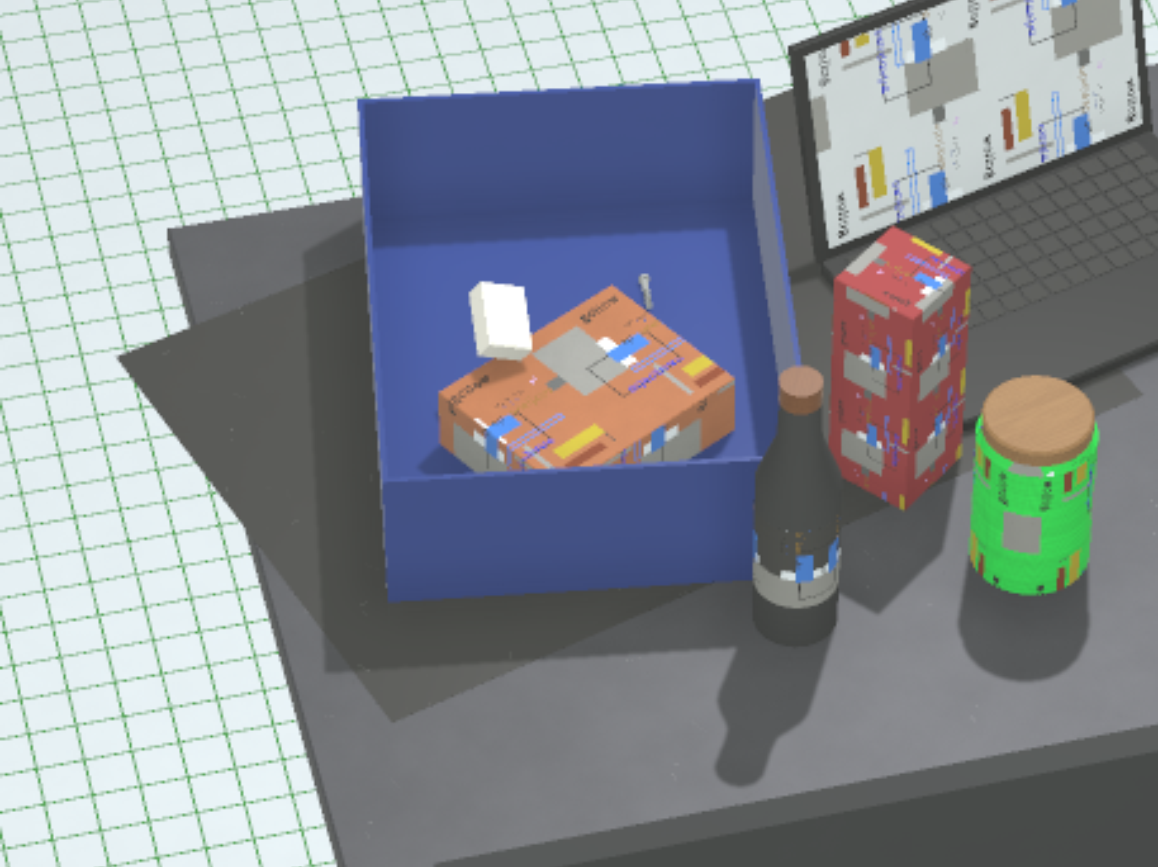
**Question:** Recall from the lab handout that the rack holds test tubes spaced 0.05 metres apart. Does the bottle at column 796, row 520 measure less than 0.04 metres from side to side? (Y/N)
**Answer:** N.

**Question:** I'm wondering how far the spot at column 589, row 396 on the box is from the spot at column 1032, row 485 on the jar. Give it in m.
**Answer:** About 0.35 metres.

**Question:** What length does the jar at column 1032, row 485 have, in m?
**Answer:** About 0.16 metres.

